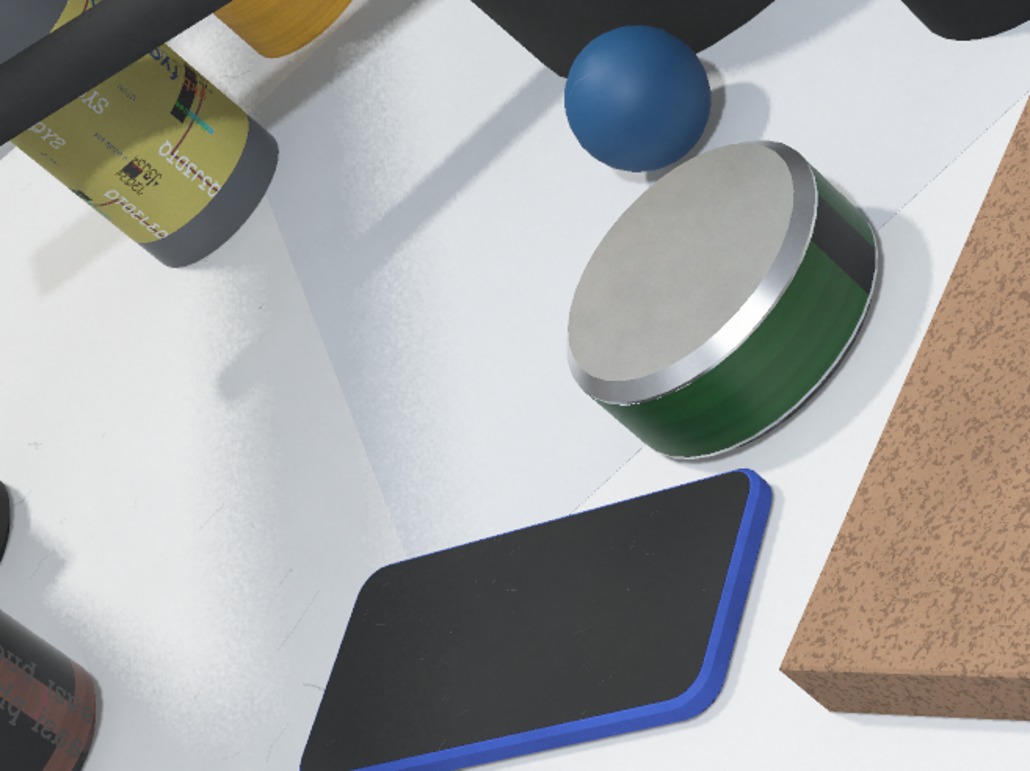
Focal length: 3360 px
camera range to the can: 86.4 centimeters.
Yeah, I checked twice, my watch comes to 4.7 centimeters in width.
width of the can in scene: 8.3 centimeters.
